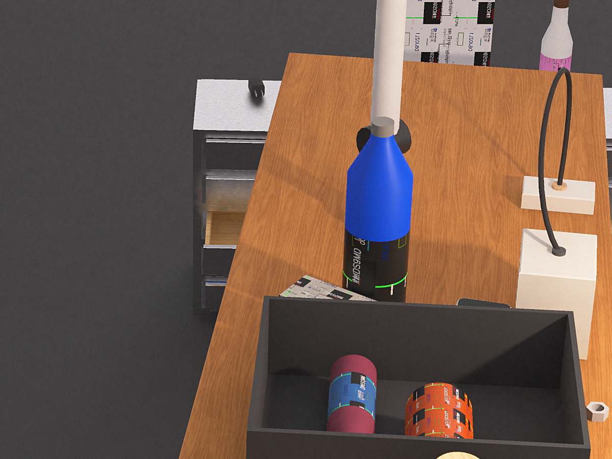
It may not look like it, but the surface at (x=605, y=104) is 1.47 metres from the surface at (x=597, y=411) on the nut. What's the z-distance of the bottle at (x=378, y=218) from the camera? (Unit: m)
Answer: 2.61 metres from the camera.
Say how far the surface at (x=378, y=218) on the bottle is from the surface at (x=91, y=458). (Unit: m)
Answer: I get 1.14 metres.
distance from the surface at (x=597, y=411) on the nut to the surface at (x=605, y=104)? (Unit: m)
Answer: 1.47 metres
